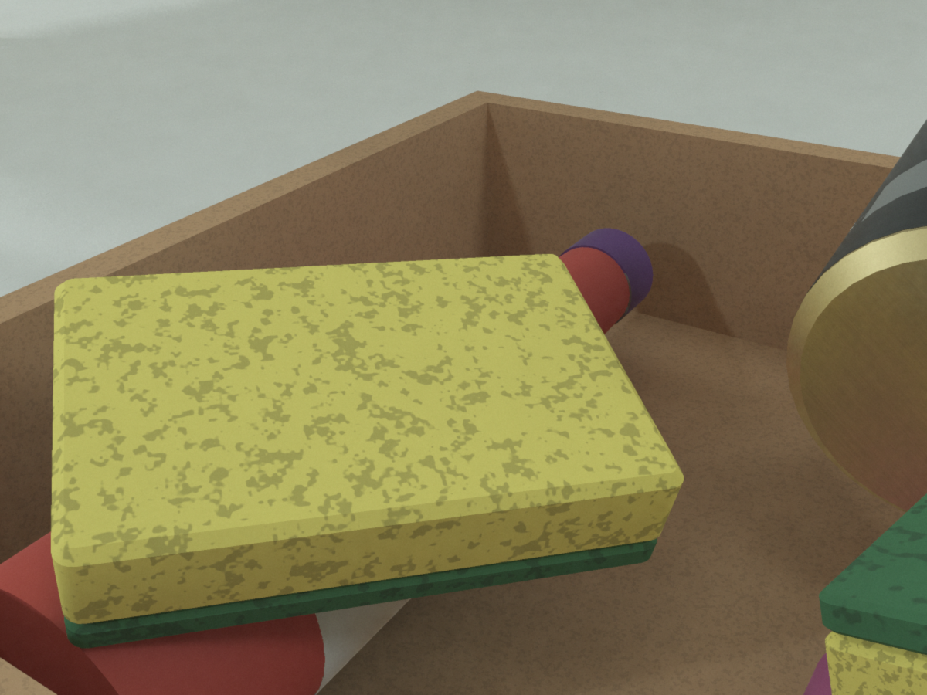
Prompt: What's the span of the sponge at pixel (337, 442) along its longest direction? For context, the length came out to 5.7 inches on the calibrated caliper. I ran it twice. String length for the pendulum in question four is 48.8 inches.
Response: 5.7 inches.

